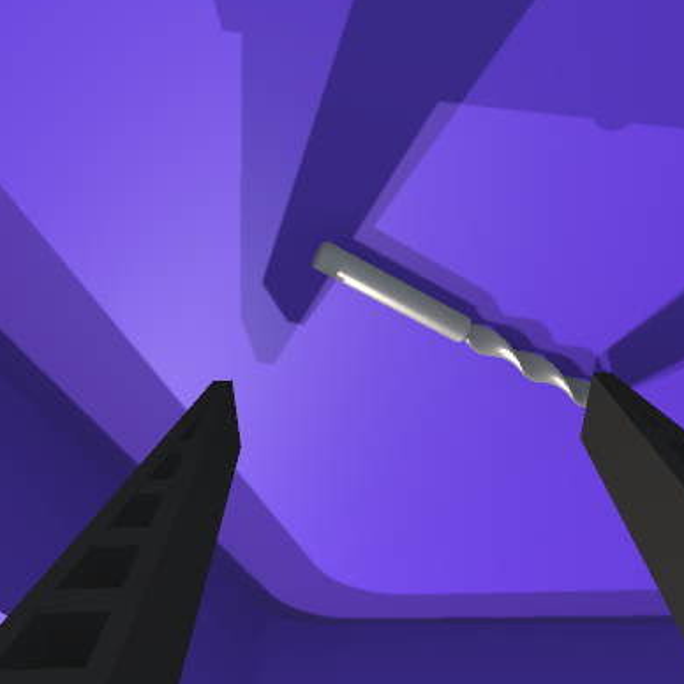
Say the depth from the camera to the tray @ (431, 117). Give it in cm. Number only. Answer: 7.4
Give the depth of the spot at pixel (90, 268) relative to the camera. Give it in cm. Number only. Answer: 10.5
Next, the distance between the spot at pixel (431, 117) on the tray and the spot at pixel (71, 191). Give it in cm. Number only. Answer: 6.1
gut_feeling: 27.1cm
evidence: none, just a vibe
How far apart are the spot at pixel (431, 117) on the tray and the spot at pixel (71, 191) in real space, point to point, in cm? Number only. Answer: 6.1
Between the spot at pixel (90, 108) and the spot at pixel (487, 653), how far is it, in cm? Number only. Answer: 21.4
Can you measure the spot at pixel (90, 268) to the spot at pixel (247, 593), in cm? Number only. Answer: 15.7
